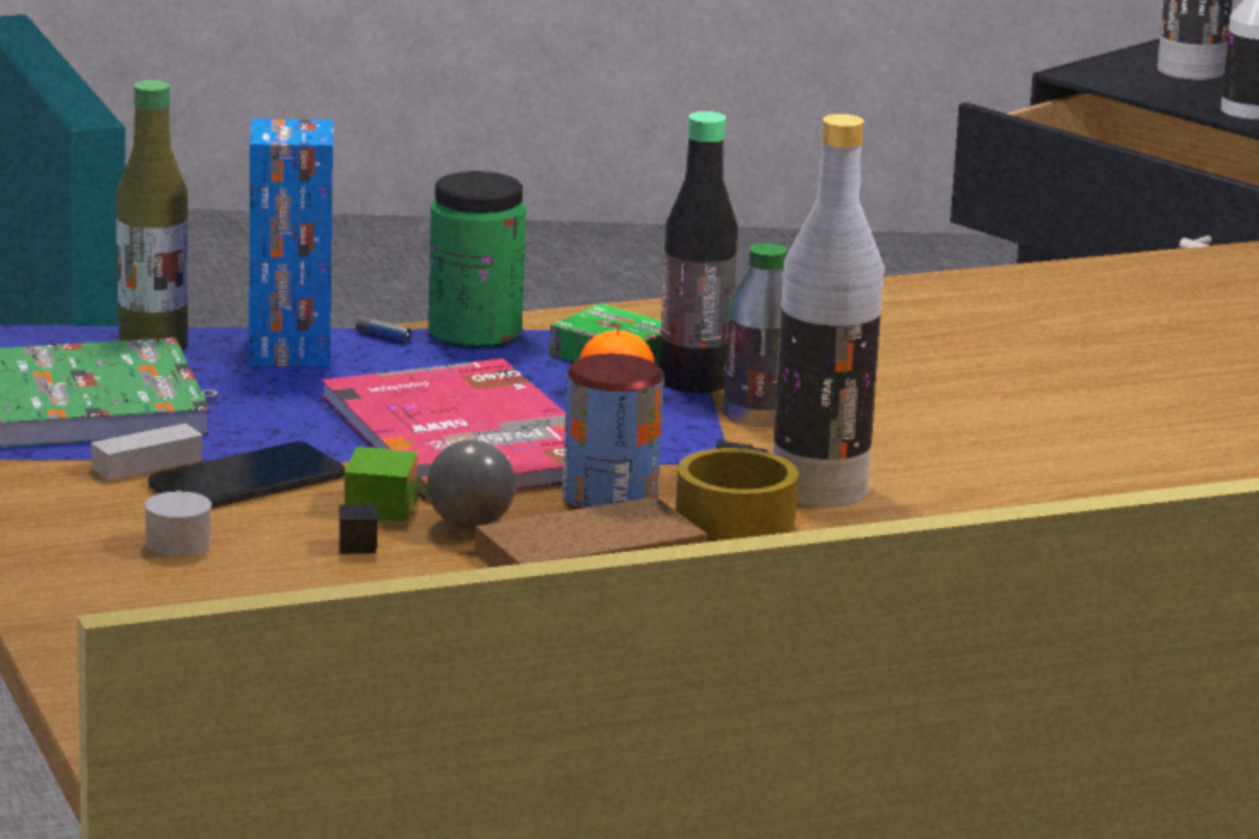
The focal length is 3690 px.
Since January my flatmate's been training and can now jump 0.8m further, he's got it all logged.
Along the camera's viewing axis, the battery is 3.2m out.
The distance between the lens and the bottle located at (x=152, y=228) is 3.1m.
